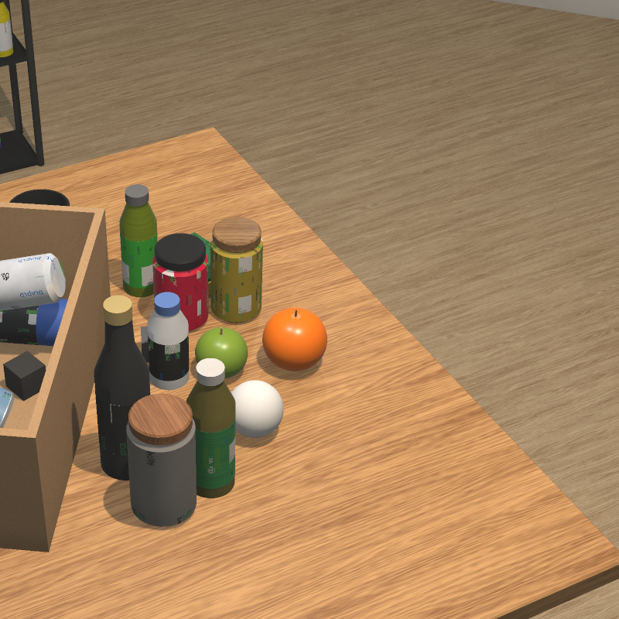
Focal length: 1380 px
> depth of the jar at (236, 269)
1.71 metres
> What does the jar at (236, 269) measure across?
0.06 metres
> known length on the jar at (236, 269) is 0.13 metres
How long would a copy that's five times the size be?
0.65 metres
